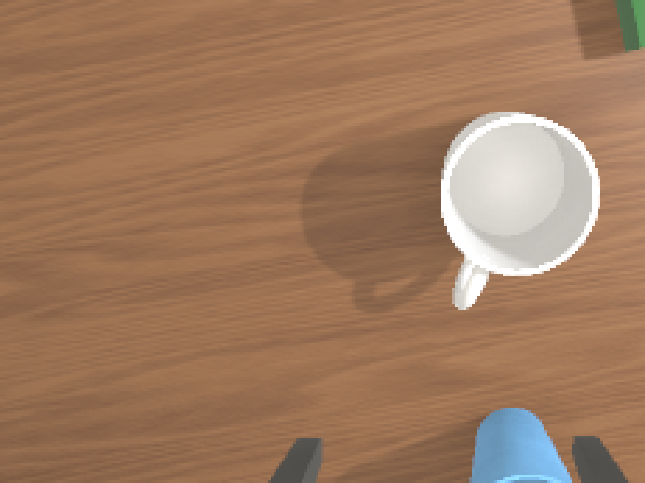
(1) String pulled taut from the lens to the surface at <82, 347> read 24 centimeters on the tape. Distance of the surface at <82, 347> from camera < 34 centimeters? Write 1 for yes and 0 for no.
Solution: 1
